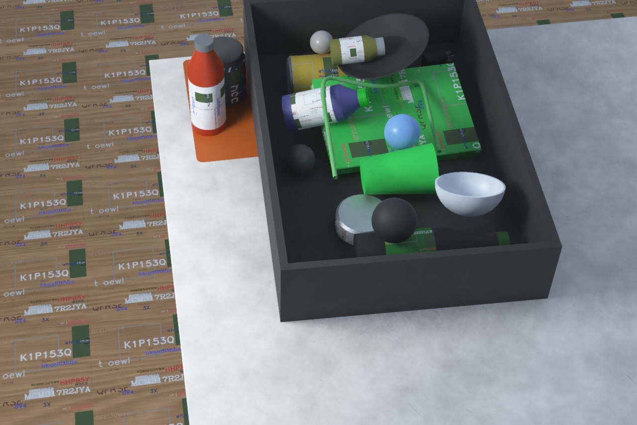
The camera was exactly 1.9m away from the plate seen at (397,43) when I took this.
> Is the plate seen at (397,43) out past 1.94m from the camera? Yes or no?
No
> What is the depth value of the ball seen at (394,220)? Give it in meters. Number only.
1.62
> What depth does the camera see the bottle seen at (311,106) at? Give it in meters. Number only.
1.8
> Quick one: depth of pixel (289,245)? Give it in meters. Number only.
1.73
